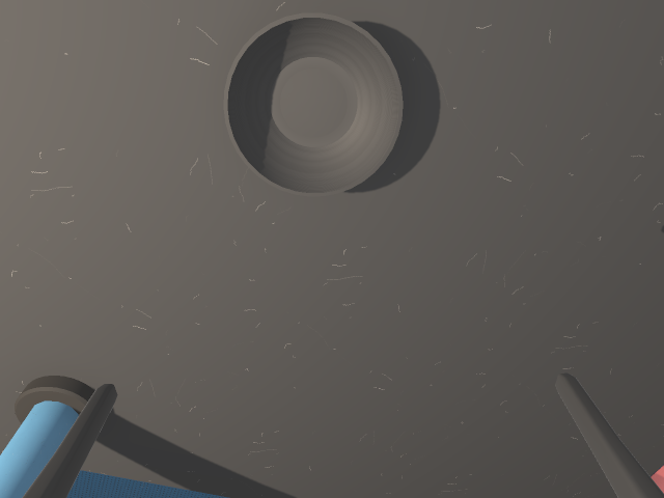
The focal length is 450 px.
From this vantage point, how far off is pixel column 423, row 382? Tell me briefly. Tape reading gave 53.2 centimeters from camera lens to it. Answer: 53.2 centimeters.
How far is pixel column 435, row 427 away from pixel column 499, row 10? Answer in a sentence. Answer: It comes to 47.1 centimeters.
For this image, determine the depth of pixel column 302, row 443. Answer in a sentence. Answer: The camera is 57.6 centimeters from pixel column 302, row 443.
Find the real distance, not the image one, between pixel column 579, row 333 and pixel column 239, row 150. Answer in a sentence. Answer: I get 42.2 centimeters.
